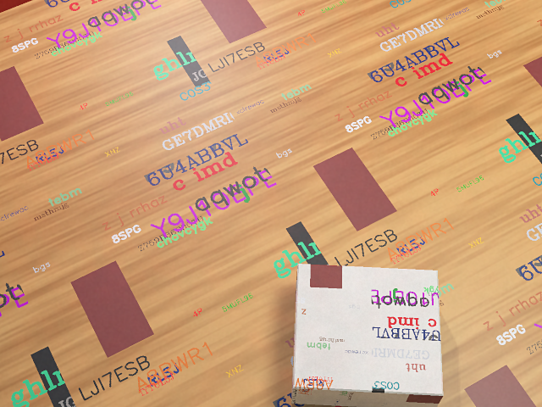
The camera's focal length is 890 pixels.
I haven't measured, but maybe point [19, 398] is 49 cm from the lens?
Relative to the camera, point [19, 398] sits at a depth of 50.2 cm.
